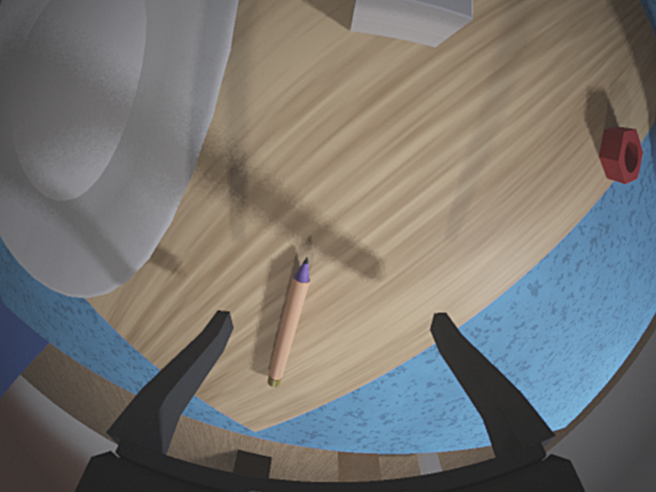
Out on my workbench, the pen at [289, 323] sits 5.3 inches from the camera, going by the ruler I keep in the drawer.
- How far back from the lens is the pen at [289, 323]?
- 5.3 inches
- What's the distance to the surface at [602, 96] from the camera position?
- 3.4 inches
